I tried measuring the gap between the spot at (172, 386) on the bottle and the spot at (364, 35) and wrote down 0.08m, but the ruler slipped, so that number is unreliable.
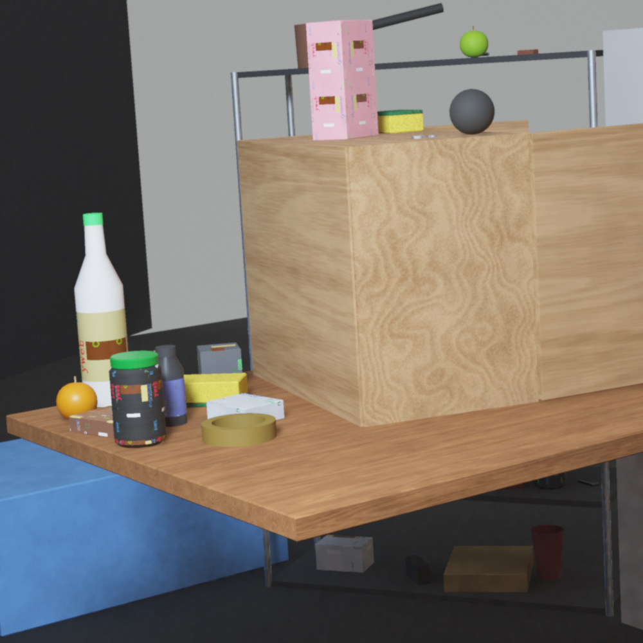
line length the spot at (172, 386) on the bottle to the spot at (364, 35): 0.63m
